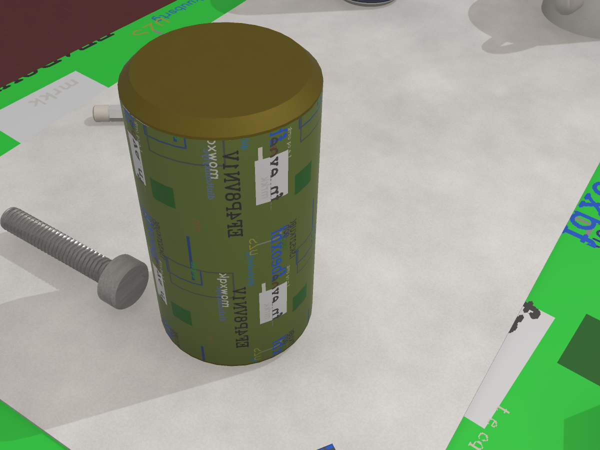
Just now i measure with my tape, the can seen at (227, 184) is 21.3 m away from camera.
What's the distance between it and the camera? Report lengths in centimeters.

That 21.3 m doesn't fit this picture. I'd estimate 21.3 centimeters.

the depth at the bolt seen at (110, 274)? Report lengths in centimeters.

Roughly 29.1 centimeters from the viewpoint.

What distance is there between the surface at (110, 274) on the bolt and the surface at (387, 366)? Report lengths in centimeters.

roughly 12.2 centimeters

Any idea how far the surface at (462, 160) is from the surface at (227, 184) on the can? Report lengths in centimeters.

They're about 20.8 centimeters apart.

